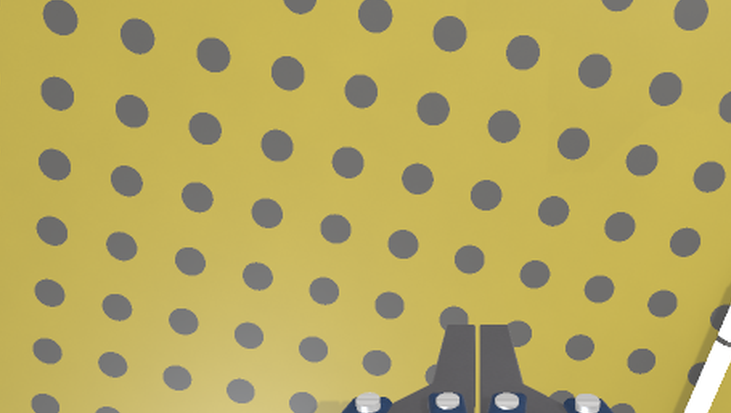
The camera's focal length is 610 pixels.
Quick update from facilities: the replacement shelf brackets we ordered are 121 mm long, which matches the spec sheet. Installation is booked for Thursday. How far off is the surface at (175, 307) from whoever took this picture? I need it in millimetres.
228
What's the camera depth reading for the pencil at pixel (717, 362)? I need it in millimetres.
193
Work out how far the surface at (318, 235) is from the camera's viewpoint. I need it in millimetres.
212
